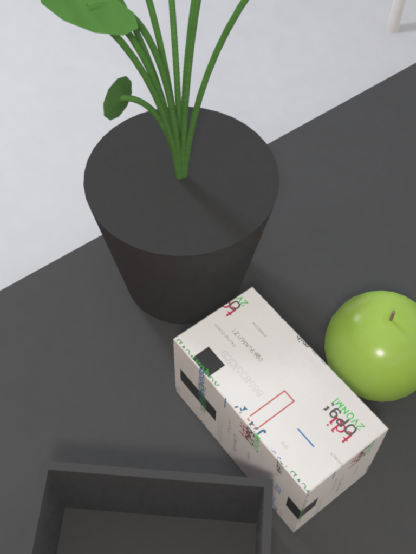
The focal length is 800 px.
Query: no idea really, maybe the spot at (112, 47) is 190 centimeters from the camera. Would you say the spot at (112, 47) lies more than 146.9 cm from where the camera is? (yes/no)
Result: yes
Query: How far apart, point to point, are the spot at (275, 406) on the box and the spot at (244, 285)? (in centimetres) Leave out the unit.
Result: 16.2
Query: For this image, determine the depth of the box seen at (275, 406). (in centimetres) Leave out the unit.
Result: 49.8
